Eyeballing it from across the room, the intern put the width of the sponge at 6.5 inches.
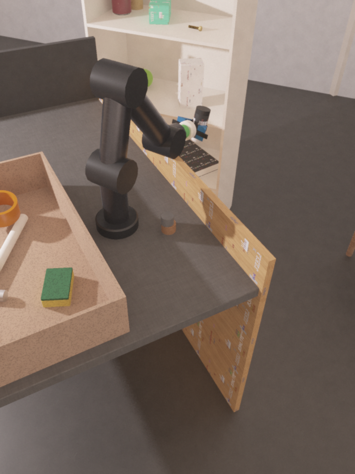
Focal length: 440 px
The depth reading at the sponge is 39.2 inches.
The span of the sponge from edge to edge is 2.6 inches.
